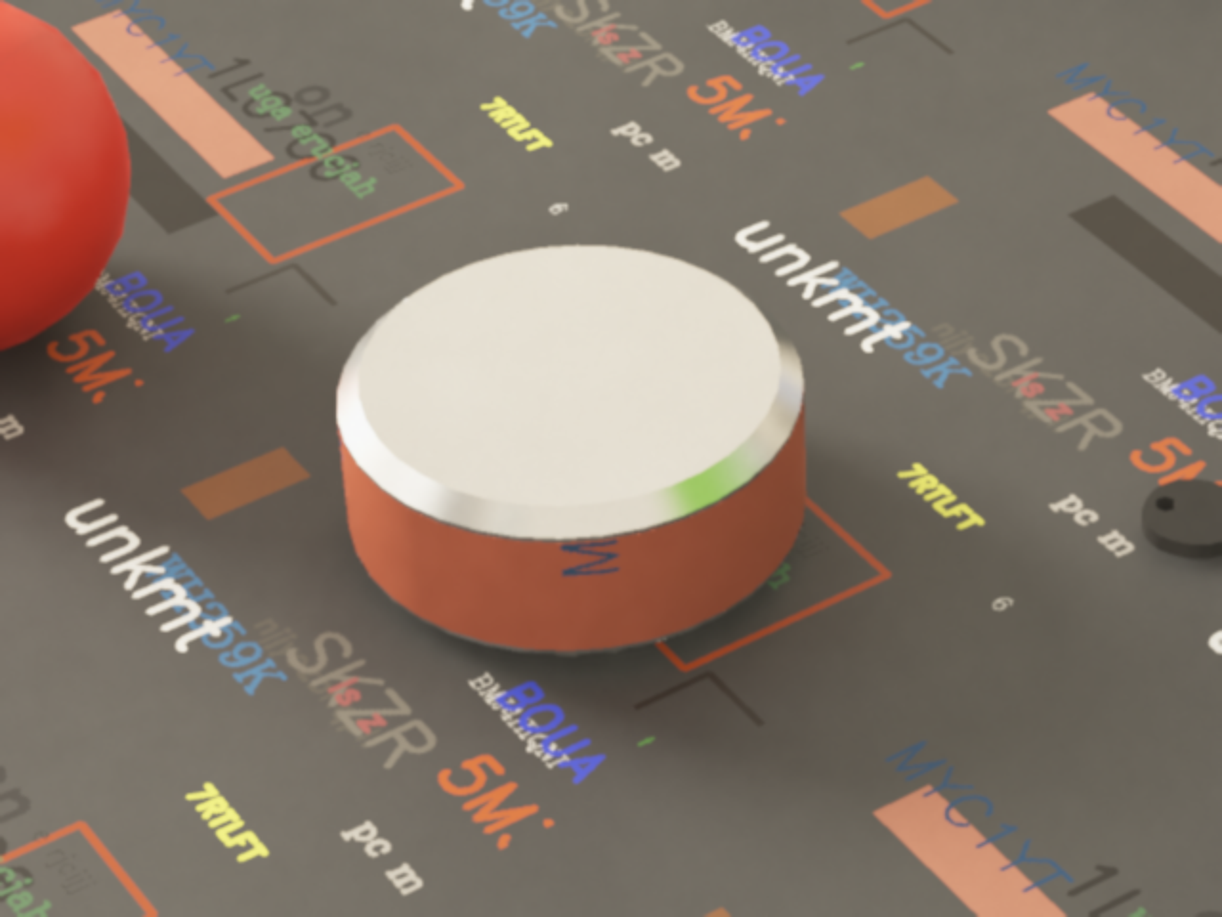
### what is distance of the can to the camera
0.764 meters

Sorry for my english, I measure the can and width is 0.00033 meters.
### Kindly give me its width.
About 0.084 meters, going by the photo. Is 0.00033 meters a typo?

